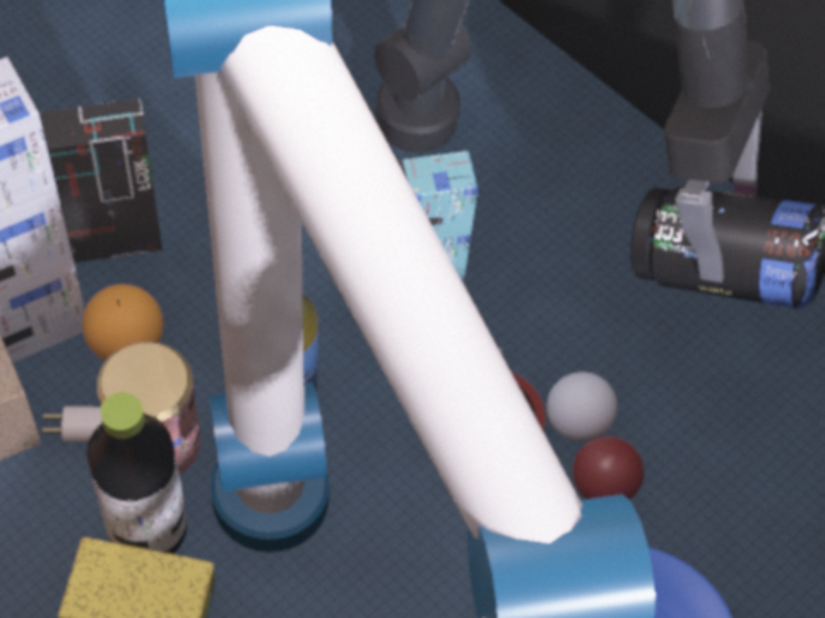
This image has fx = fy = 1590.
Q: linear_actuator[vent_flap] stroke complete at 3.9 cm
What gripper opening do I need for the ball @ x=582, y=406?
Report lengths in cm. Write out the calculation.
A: Distance ≈ 128.6 cm
Opposite edges: (557, 431), (607, 381)
Size in pixels = sqrt((607 - 557)^2 + (431 - 381)^2) = 71 px
Actual size = distance * size in pixels / focal length = 128.6 * 71 / 1590 = 5.7 cm
